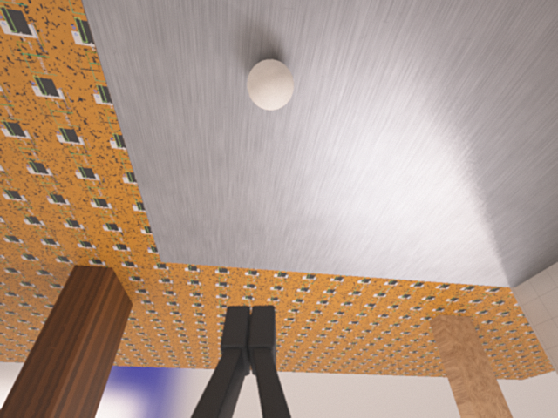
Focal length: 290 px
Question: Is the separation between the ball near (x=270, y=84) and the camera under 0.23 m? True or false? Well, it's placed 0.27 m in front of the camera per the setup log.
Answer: false

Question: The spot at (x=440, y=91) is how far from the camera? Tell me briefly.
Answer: The distance between the lens and the spot at (x=440, y=91) is 0.321 m.

